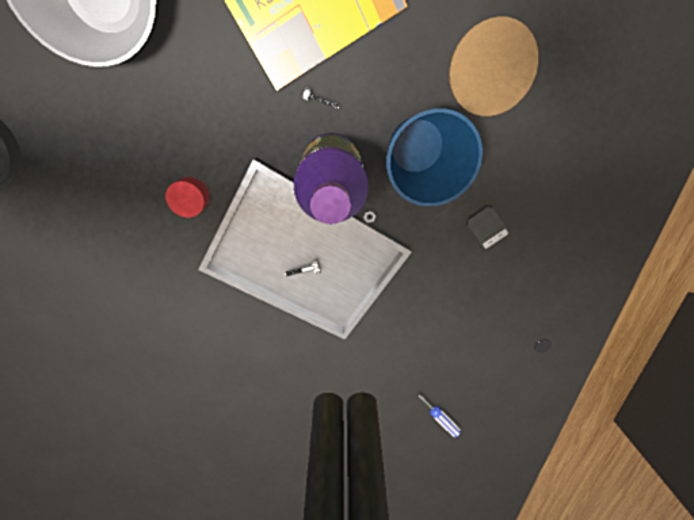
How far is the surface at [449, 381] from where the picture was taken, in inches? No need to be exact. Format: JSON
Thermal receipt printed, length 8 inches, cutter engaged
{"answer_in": 23}

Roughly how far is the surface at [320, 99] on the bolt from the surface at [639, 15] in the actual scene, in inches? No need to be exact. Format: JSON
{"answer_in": 13}

